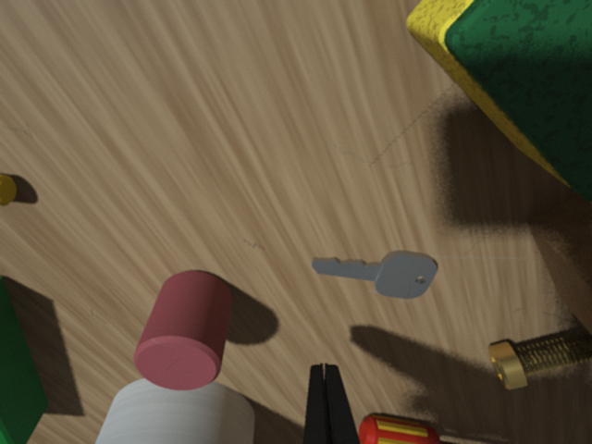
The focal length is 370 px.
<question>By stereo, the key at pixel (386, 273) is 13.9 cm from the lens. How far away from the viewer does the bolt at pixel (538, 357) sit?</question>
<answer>approx. 15.4 cm</answer>
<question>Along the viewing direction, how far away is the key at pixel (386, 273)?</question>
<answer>13.9 cm</answer>
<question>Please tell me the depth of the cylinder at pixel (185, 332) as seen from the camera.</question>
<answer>approx. 11.6 cm</answer>
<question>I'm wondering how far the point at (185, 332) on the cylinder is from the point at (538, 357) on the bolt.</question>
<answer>approx. 14.3 cm</answer>
